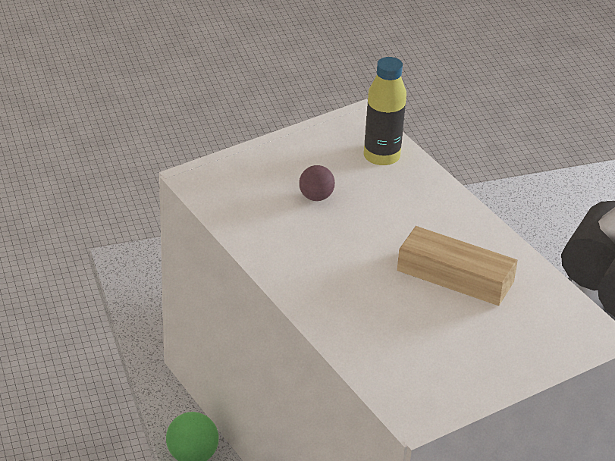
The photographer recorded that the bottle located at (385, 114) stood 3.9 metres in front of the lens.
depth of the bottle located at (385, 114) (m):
3.9
